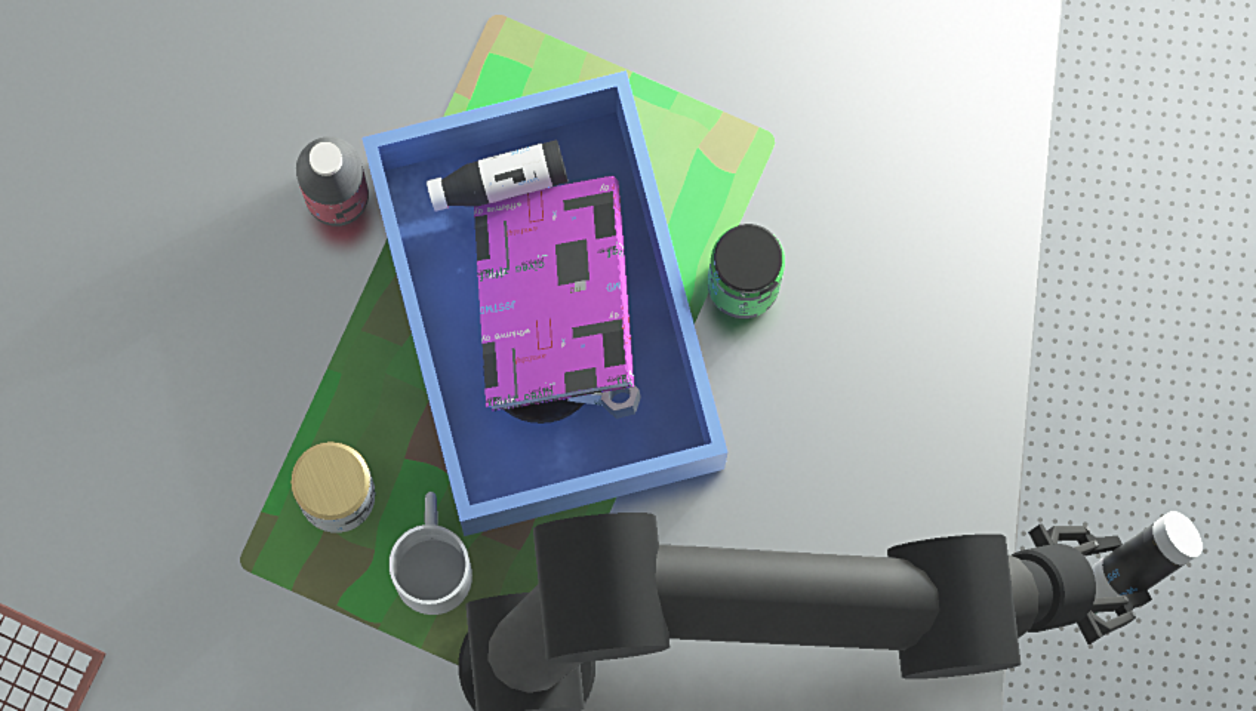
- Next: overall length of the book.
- 0.7 ft.
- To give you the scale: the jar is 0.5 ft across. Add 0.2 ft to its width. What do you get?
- 0.7 ft.
